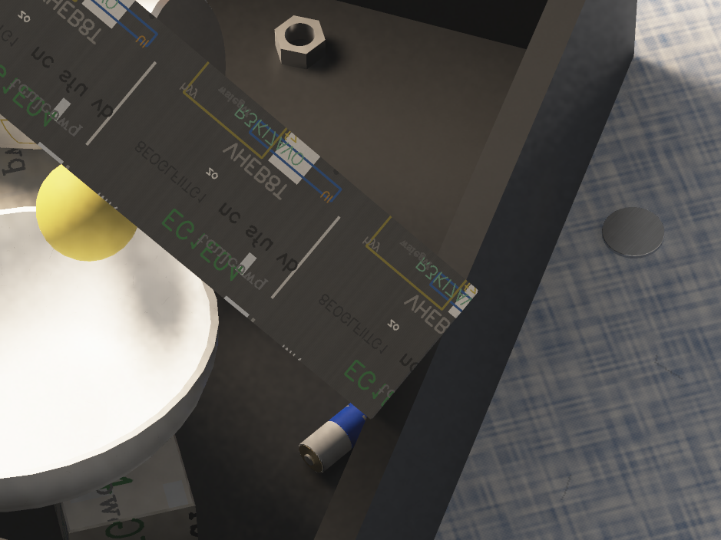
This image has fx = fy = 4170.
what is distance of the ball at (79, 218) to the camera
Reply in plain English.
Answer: The ball at (79, 218) sits about 1.57 meters away.
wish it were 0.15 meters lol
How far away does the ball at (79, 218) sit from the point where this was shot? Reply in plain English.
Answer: About 1.57 meters.
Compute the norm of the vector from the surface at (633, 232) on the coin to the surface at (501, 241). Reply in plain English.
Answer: It's about 0.13 meters.
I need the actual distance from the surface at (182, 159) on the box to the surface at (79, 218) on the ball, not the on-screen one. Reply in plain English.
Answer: Around 0.18 meters, point to point.
